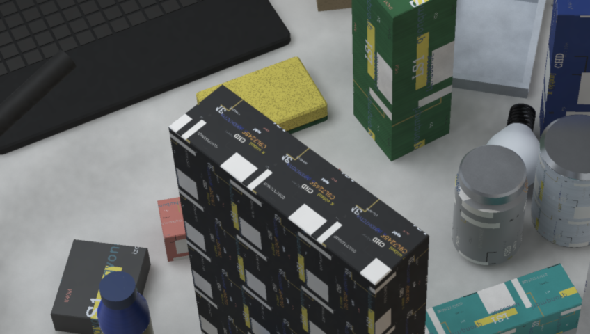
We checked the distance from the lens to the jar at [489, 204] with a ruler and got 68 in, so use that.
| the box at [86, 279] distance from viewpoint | 70.4 in |
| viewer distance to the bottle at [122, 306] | 64.5 in |
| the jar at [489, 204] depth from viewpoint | 68 in |
